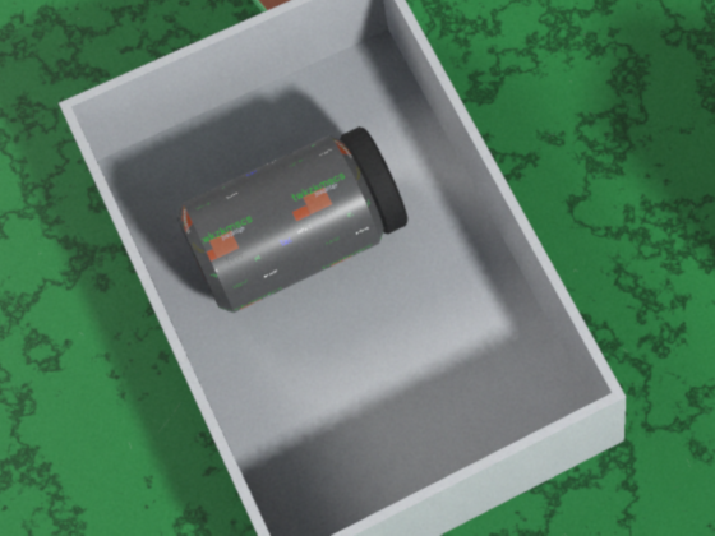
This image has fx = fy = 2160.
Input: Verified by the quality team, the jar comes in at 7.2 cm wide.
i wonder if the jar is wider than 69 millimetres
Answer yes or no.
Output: yes
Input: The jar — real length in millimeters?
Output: about 125 millimetres
